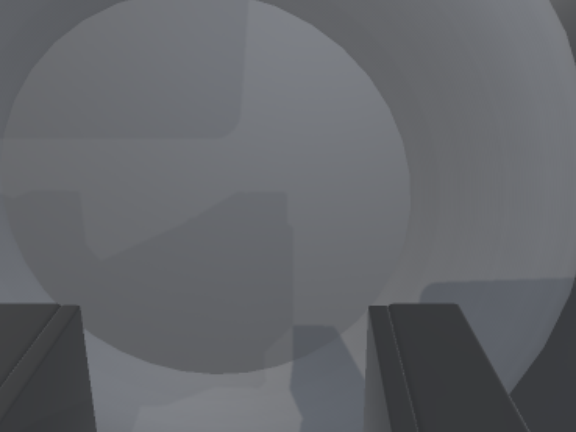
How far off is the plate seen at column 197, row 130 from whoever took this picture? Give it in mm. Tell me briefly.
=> About 164 mm.
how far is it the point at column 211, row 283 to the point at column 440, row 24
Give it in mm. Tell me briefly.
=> Looks like 94 mm.
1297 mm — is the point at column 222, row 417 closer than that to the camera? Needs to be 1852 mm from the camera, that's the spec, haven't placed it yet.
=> yep
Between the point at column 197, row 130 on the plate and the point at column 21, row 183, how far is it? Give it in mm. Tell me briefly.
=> roughly 51 mm
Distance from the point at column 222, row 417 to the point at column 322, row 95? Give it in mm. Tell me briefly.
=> Roughly 102 mm in a straight line.
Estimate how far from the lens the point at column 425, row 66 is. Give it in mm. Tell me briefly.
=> 149 mm, roughly.
